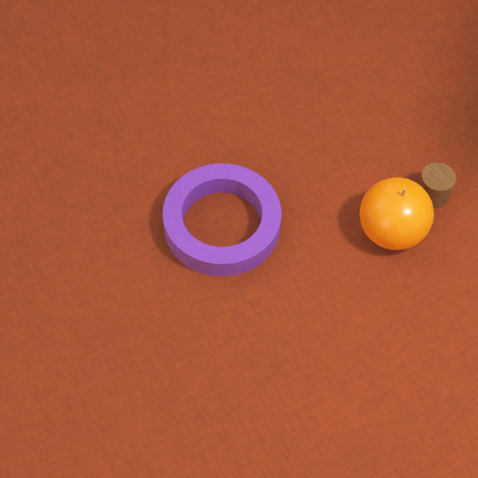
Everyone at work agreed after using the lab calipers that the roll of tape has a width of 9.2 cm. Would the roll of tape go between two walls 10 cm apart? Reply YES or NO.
YES
